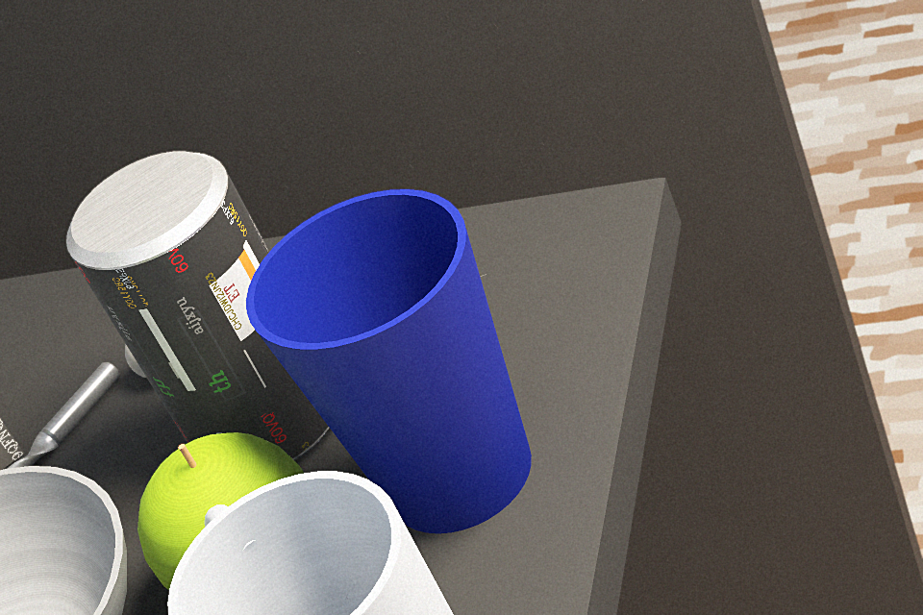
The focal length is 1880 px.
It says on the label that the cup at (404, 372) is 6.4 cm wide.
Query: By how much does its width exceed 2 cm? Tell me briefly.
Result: Going by the figure you gave, it's 4.4 cm.
